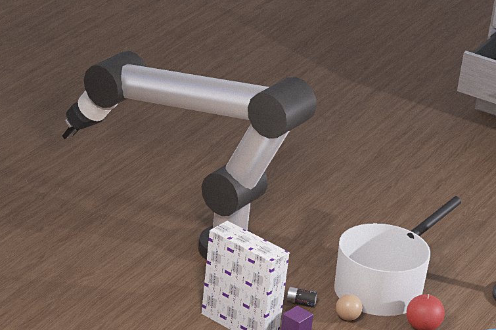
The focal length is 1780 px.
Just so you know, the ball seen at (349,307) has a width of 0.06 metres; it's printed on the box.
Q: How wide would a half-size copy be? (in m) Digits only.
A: 0.03
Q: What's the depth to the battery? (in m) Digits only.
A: 4.24
